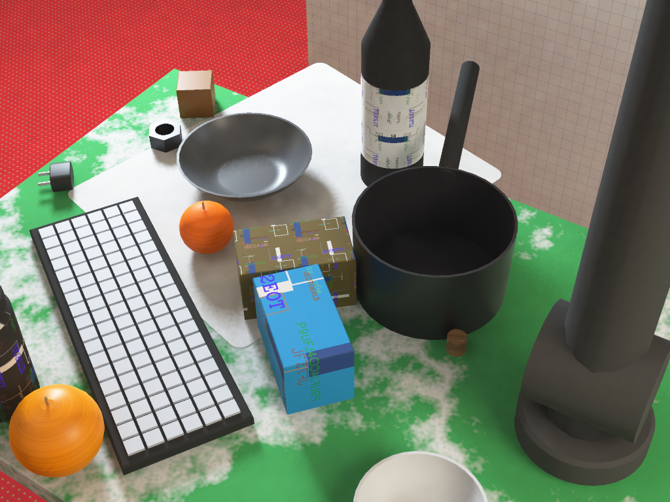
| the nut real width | 4 cm. |
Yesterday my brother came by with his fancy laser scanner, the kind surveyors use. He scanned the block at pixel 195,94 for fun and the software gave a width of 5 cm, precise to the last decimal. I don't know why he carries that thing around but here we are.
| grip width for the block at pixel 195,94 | 5 cm. |
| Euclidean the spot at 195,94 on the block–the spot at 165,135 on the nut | 8 cm. |
